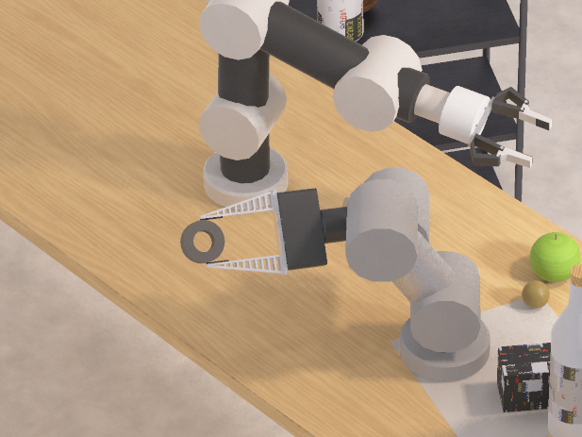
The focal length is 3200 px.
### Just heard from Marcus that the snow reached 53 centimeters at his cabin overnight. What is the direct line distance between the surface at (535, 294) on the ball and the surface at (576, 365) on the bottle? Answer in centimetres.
Straight line: 32 centimeters.

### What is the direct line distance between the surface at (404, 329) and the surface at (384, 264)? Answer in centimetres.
Somewhere around 20 centimeters.

